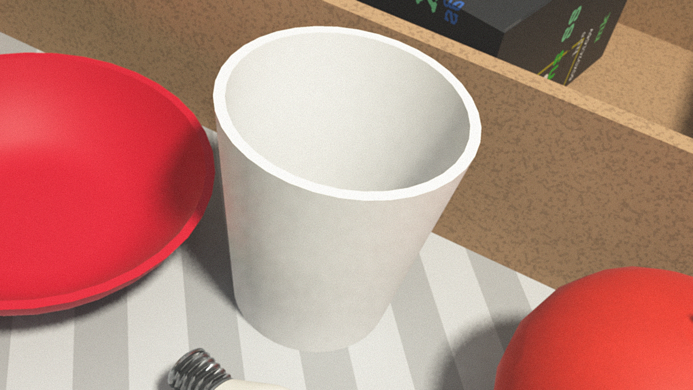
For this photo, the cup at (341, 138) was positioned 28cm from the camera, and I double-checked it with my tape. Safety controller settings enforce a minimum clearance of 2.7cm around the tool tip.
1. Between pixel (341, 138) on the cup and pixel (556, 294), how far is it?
Roughly 8.8cm
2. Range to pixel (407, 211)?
Roughly 21.8cm
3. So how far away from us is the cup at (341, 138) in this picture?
28cm
